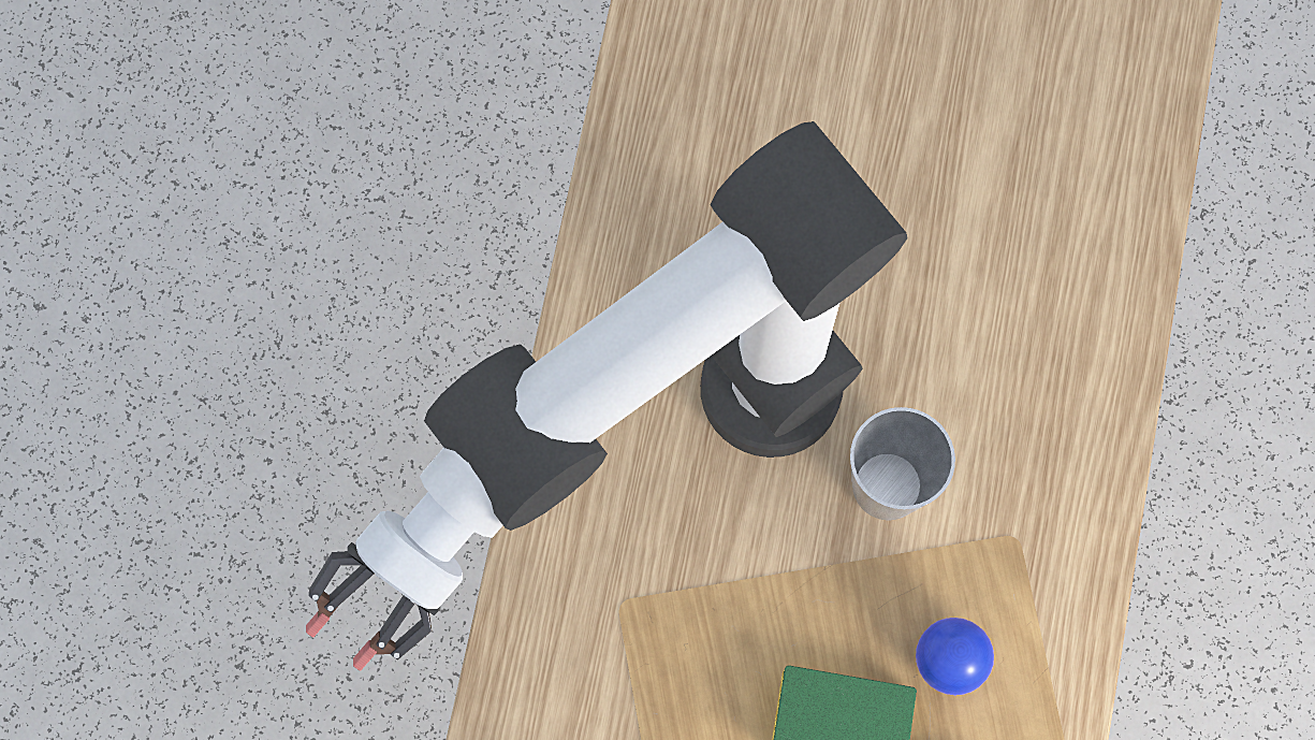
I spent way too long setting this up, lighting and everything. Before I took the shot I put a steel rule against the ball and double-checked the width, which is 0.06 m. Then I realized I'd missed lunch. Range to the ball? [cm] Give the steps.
Real span ≈ 6.0 cm (given)
Edges: (927, 629), (981, 683)
Span in pixels = √((981 − 927)² + (683 − 629)²) = 76 px
Focal length ≈ 2480 px
Distance = focal length × real span / span in pixels = 2480 × 6.0 / 76 = 195.8 cm
